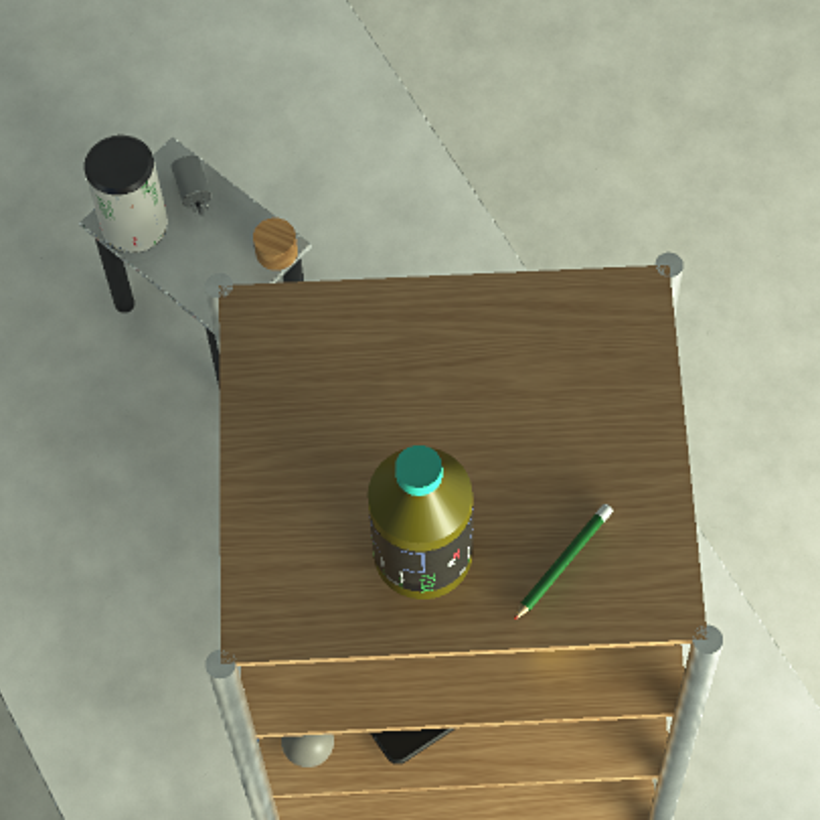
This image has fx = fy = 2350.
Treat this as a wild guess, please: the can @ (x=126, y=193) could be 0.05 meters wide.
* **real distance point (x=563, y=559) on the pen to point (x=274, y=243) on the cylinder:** 0.74 meters
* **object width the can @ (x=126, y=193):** 0.06 meters
